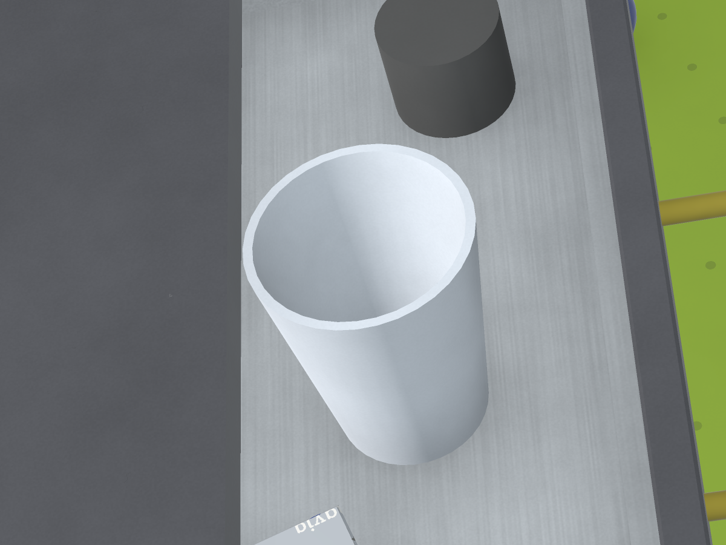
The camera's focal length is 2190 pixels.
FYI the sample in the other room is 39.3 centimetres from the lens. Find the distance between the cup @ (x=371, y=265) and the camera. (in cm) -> 70.2 centimetres
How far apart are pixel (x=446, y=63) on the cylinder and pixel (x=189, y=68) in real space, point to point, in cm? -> 13.6 centimetres
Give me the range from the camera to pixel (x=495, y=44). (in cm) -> 76.4 centimetres
